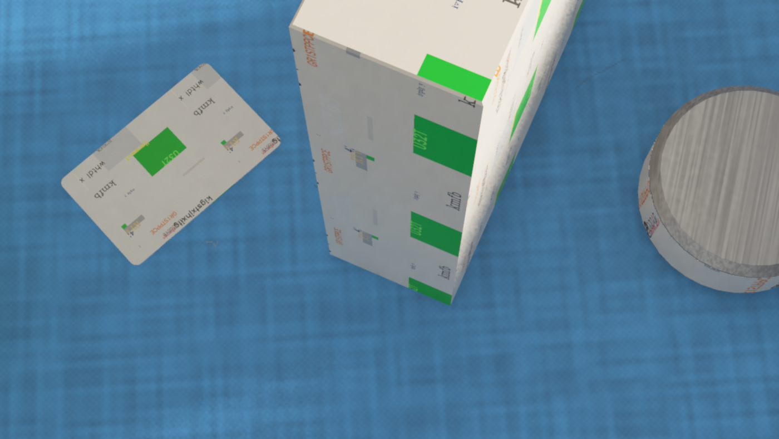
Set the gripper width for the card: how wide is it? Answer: 5 centimeters
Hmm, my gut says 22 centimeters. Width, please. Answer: 5 centimeters
